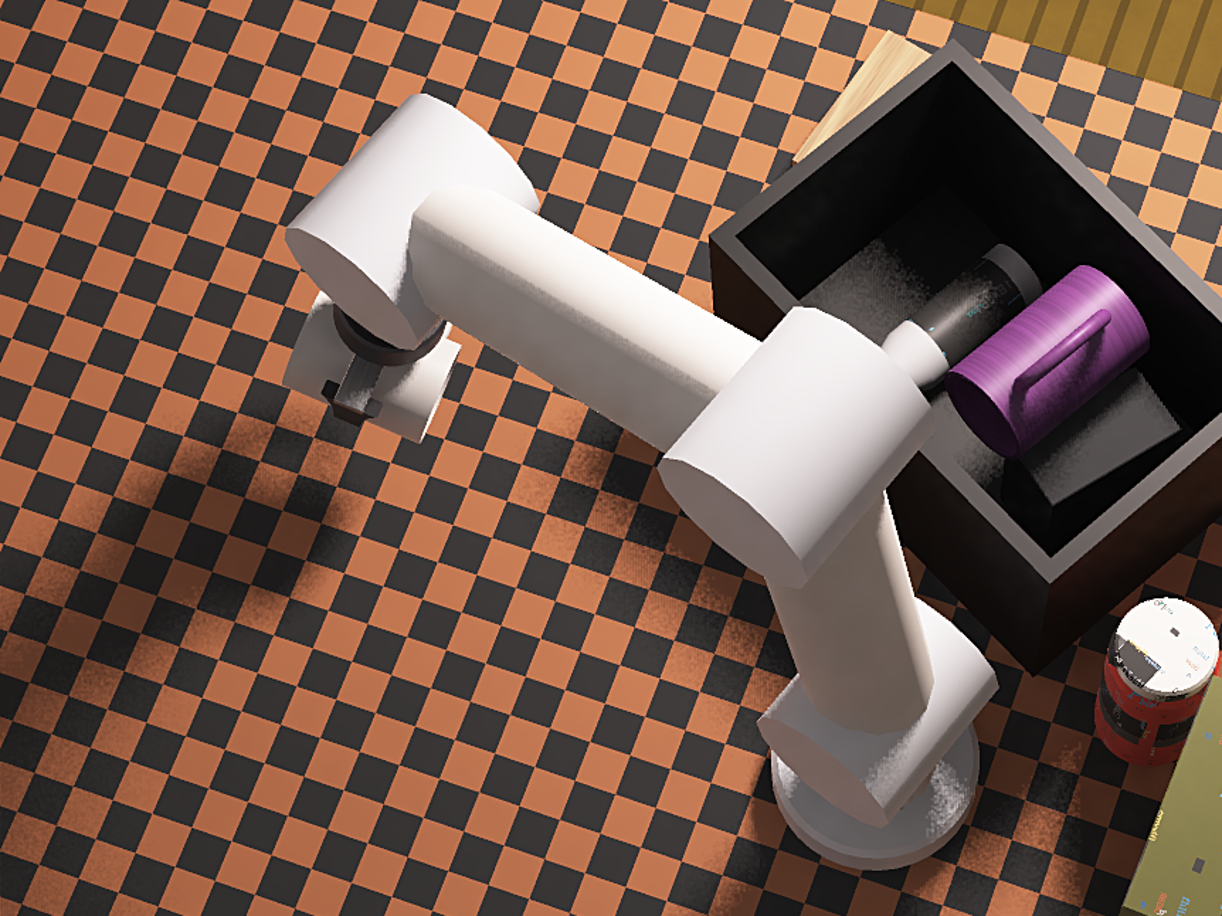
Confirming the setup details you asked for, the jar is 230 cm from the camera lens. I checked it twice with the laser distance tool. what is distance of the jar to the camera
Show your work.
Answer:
Distance ≈ 230.0 cm (as stated)
There's nothing to calculate: the depth is 230.0 cm.
